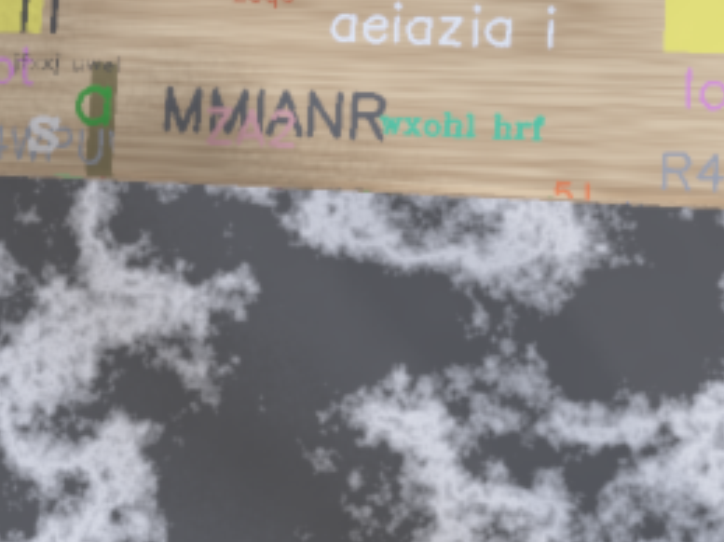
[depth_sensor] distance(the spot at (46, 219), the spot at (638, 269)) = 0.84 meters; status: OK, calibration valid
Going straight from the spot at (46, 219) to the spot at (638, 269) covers 0.84 meters.
